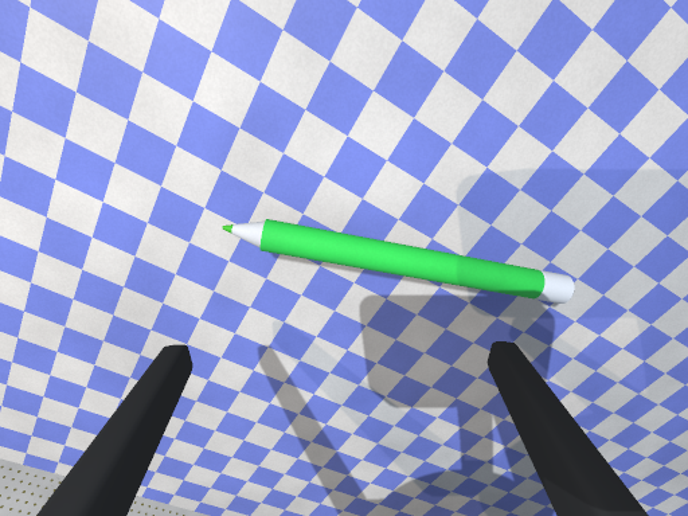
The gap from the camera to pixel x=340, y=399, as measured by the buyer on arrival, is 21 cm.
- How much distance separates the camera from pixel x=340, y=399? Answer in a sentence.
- That's 21 cm.
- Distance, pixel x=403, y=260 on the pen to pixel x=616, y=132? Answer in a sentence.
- It comes to 10 cm.
